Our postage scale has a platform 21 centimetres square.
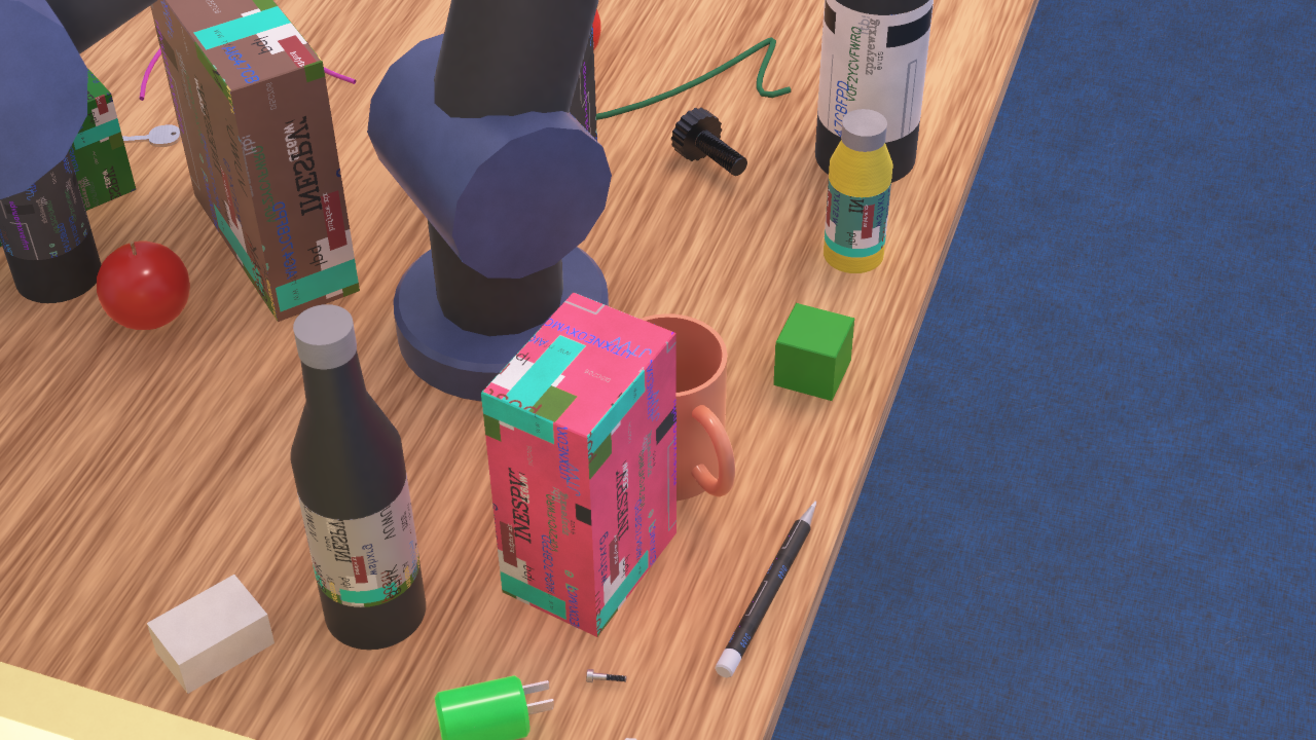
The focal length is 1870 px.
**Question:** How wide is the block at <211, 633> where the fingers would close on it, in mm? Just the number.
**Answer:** 61

